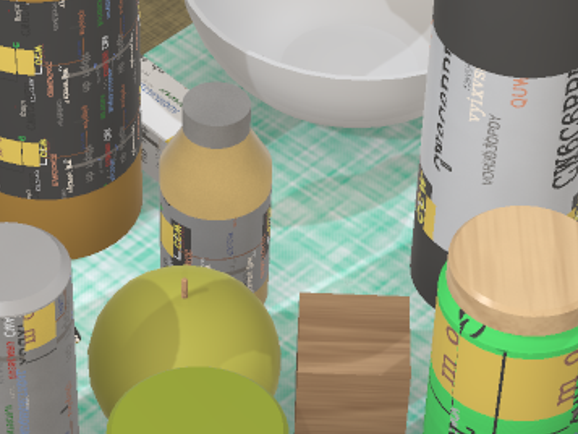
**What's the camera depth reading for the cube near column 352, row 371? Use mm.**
It's 1017 mm away.

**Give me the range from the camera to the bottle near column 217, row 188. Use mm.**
Roughly 1046 mm.

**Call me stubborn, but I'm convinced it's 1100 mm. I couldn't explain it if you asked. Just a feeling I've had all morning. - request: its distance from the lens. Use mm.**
I'd say 1046 mm.

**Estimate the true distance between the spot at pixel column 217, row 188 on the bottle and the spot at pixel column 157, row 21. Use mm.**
About 1418 mm, straight-line.

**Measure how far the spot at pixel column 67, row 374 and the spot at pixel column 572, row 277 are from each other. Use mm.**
About 208 mm apart.

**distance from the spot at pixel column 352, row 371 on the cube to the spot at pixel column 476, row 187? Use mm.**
They're about 102 mm apart.

